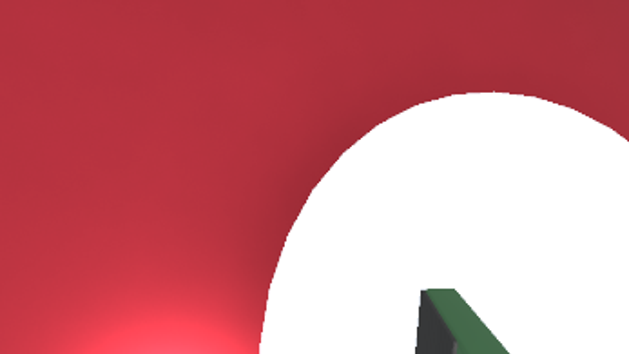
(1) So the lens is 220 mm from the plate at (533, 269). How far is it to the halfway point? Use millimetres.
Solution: 110 mm
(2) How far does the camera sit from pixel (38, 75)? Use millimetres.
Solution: 168 mm
